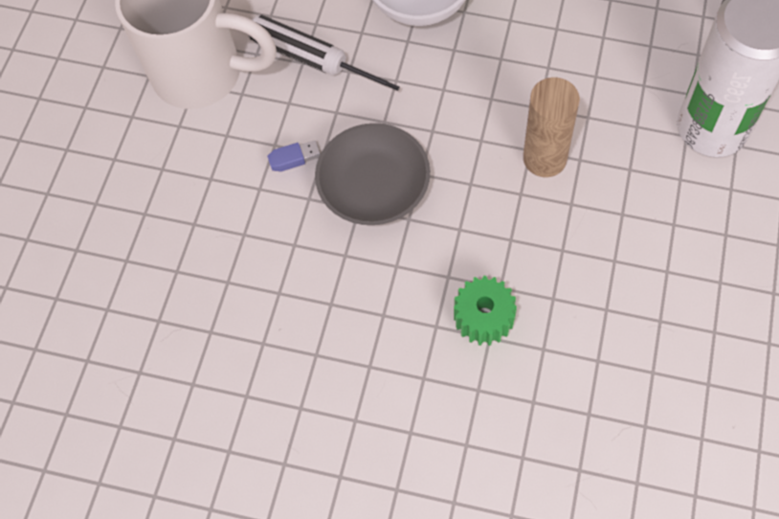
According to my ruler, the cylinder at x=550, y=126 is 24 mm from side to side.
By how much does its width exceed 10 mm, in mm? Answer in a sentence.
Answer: It works out to 14 mm.
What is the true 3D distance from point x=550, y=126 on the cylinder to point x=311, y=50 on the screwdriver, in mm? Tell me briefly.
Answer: 154 mm
